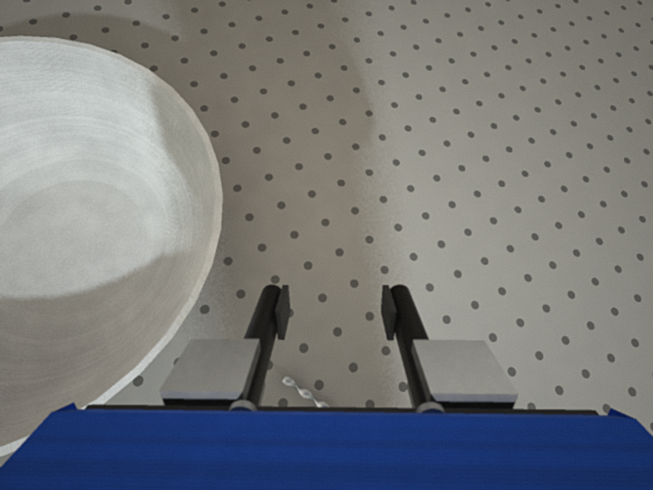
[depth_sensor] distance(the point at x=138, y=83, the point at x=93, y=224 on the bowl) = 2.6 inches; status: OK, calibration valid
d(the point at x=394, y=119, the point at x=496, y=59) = 3.4 inches
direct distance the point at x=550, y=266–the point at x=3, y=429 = 9.2 inches
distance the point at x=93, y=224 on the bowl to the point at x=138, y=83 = 2.6 inches
